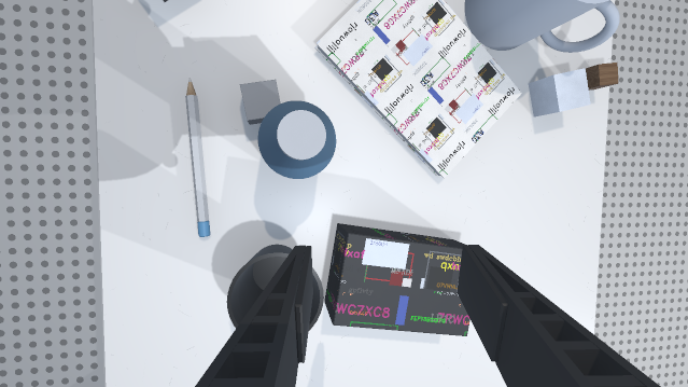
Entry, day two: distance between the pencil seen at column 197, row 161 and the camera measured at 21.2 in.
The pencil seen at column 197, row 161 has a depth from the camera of 21.2 in.
